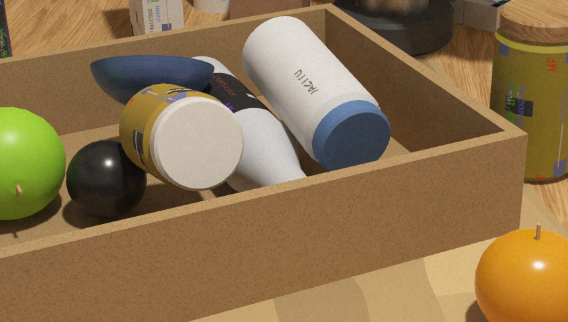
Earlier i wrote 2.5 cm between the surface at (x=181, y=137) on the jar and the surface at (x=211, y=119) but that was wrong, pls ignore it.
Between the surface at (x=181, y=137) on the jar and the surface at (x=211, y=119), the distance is 2.2 cm.
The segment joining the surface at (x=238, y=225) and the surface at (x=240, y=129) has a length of 6.6 cm.
